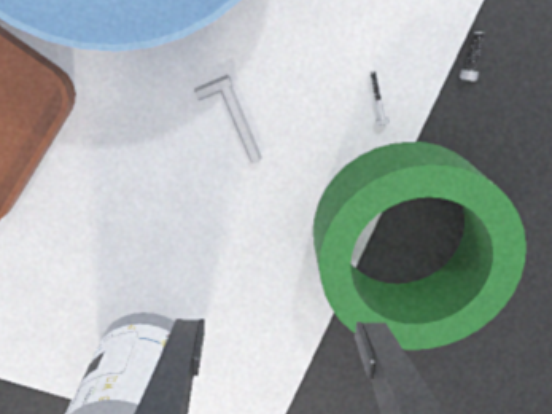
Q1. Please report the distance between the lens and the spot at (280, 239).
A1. ~361 mm

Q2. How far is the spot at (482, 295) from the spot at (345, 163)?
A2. ~106 mm

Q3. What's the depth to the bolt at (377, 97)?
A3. ~326 mm

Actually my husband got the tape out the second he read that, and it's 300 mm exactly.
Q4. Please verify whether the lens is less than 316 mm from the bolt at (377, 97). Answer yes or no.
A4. Yes

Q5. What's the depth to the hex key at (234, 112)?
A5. ~300 mm

